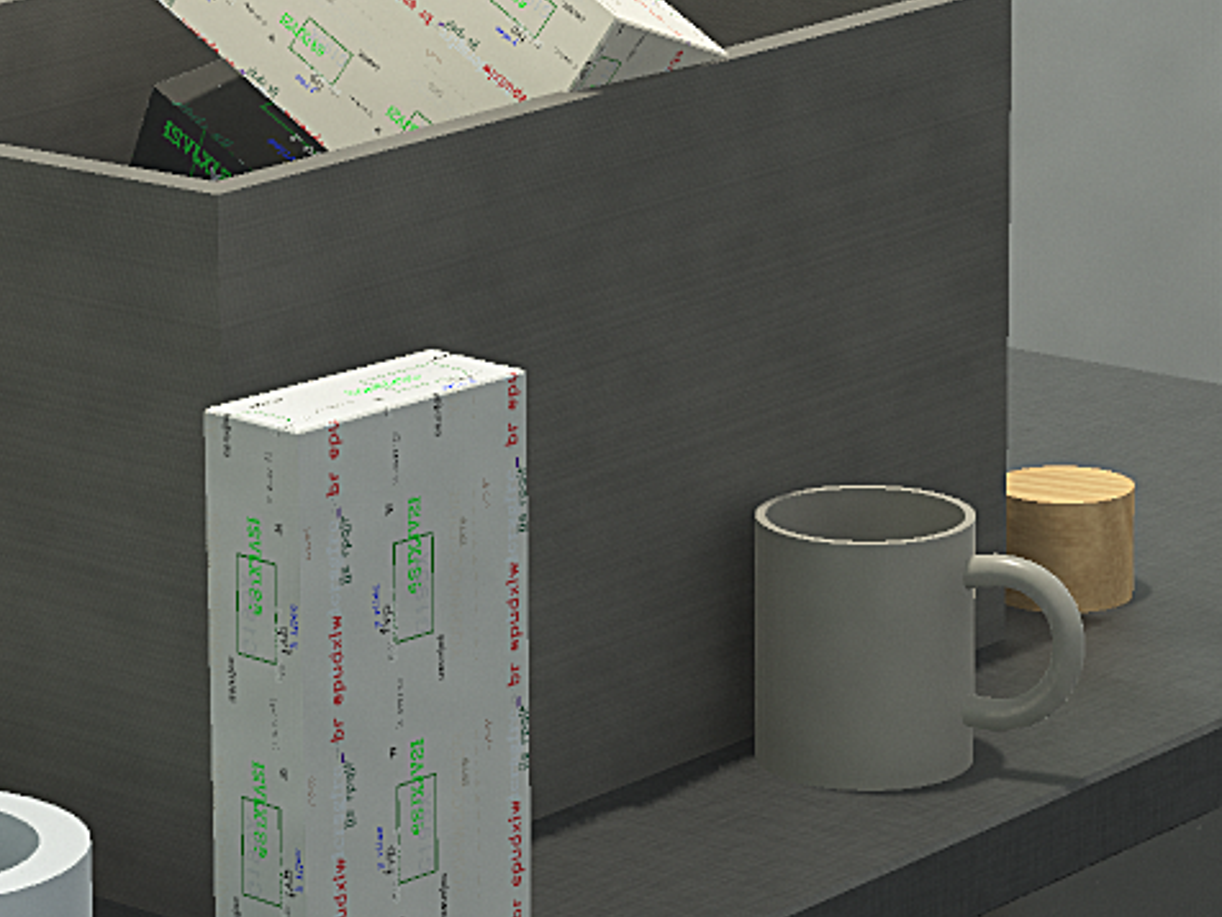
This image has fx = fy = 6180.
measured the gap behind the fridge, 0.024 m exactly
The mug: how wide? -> 0.1 m
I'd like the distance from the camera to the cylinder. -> 2.07 m
